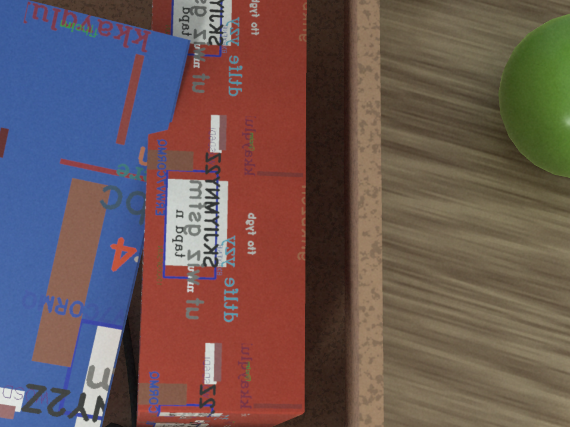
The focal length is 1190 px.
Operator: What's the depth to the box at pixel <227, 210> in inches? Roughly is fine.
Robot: 18
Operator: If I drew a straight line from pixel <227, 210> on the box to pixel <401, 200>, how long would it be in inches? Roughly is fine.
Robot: 7
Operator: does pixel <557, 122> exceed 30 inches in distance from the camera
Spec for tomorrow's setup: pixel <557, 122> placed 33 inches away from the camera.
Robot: No.
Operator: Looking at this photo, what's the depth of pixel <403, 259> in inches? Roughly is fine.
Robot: 24
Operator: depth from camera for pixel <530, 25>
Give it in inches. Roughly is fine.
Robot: 25
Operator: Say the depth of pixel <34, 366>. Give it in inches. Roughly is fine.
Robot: 18
